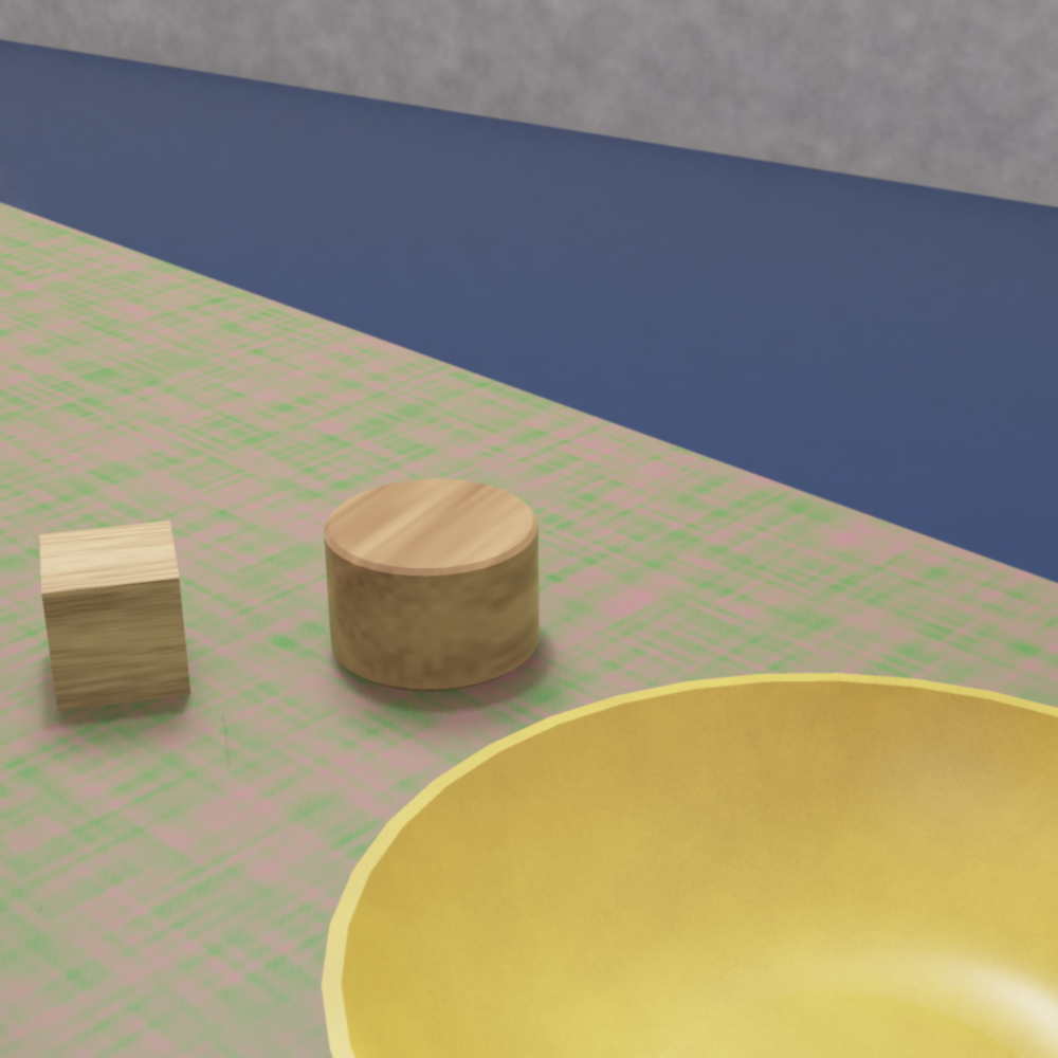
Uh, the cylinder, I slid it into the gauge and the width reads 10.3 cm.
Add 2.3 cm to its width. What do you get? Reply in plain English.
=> That would be 12.6 cm.
